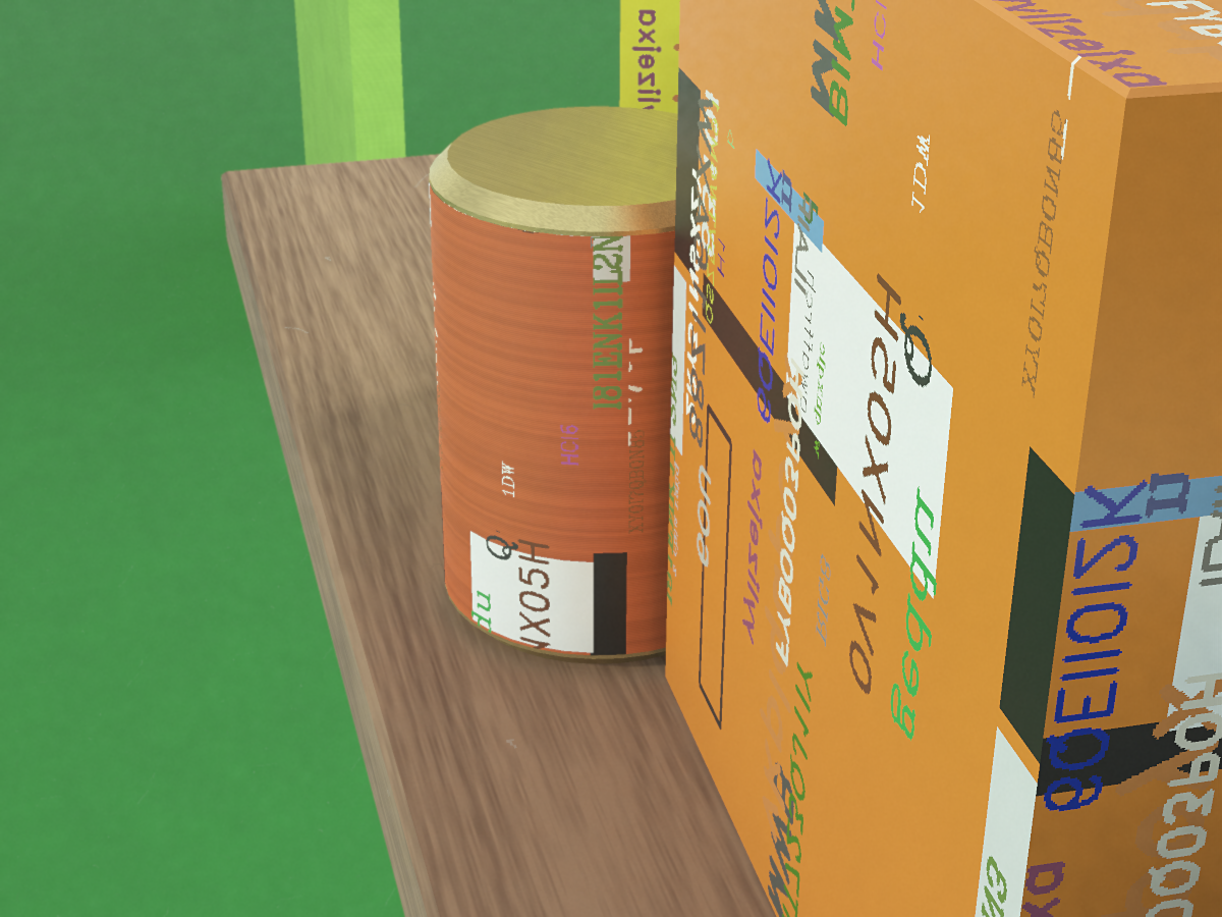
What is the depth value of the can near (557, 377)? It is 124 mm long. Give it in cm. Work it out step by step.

Physical span = 12.4 cm, as given
Edge pixels: (542, 656), (554, 109)
Span in pixels = √((554 - 542)² + (656 - 109)²) = 547 px
Focal length ≈ 1970 px
Depth = focal length · physical span / span in pixels = 1970 · 12.4 / 547 = 44.7 cm
